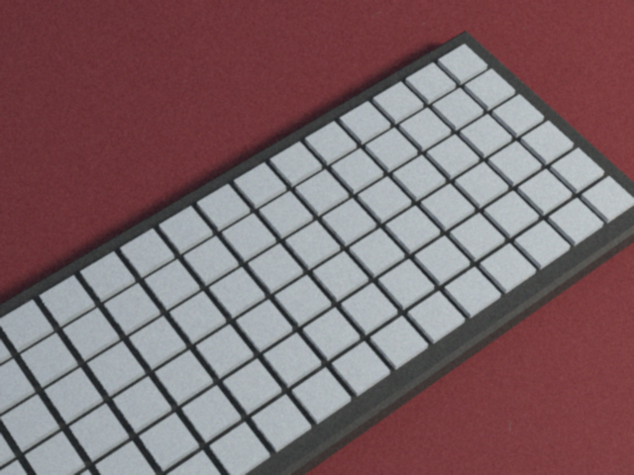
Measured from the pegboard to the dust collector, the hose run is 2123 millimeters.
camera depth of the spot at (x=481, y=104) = 521 millimeters
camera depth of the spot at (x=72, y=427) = 435 millimeters
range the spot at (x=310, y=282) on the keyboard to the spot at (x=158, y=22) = 178 millimeters
